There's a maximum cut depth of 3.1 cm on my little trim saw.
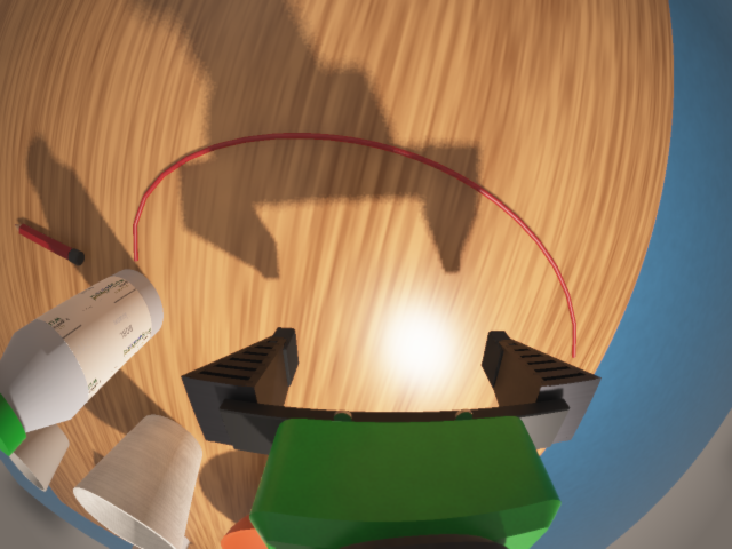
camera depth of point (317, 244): 16.1 cm
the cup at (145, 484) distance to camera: 13.4 cm
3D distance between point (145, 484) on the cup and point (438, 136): 27.7 cm
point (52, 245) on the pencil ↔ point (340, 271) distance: 21.7 cm
